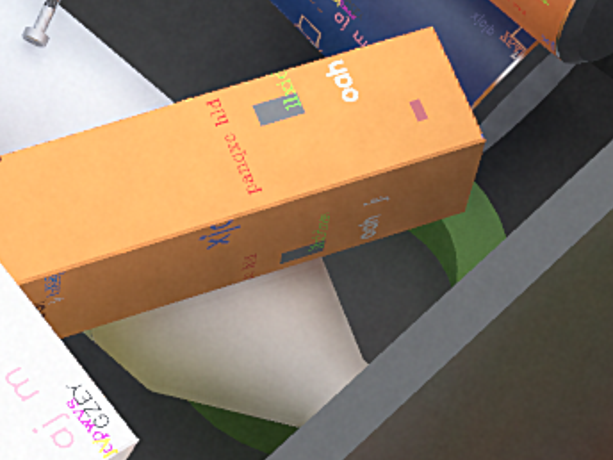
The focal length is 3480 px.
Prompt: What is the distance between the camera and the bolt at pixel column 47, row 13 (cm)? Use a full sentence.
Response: Along the camera's viewing axis, the bolt at pixel column 47, row 13 is 99.5 cm out.

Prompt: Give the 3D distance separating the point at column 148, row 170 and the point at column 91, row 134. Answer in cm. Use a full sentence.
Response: Taking depth into account, the point at column 148, row 170 and the point at column 91, row 134 are 1.9 cm apart.

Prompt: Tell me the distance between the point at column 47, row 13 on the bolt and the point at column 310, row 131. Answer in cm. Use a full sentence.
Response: The straight-line distance between the point at column 47, row 13 on the bolt and the point at column 310, row 131 is 9.9 cm.

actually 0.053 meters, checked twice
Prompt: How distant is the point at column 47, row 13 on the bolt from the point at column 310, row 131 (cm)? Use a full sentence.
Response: The point at column 47, row 13 on the bolt and the point at column 310, row 131 are 5.3 cm apart.

